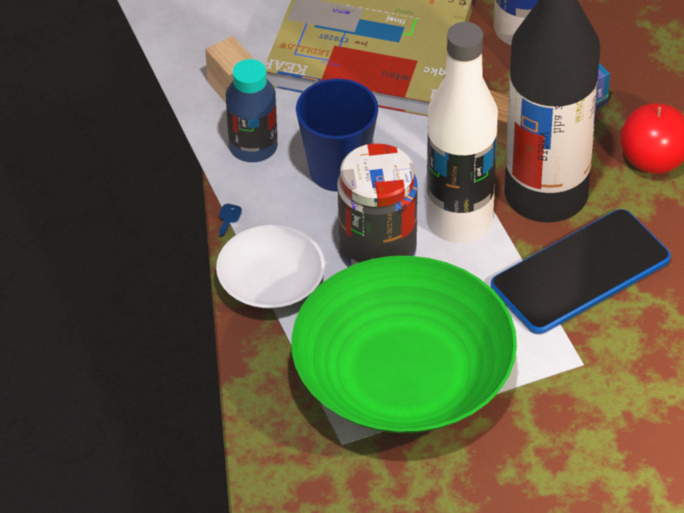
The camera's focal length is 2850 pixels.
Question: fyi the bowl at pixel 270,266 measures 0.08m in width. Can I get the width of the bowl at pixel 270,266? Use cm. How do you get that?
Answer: Physical span = 8.0 cm (from the question)
No estimate is needed, so the answer is 8.0 cm.
